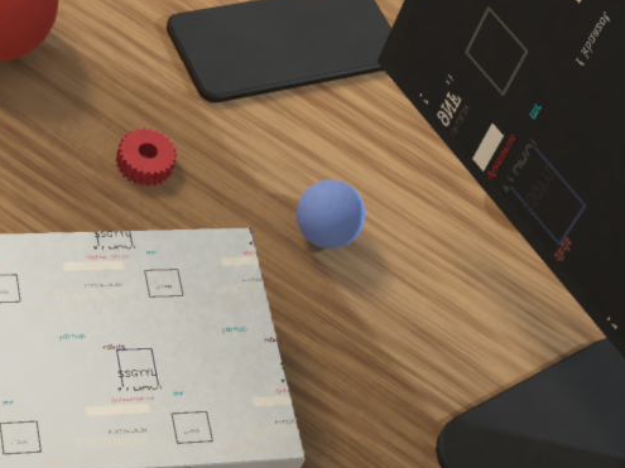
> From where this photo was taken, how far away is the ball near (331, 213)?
Around 99.6 centimeters
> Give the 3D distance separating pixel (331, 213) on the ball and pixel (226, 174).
Around 8.4 centimeters
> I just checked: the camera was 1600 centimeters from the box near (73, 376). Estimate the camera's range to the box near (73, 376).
About 85.4 centimeters, going by the photo. Is 1600 centimeters a typo?
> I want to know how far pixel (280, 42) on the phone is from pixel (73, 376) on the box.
Around 34.5 centimeters
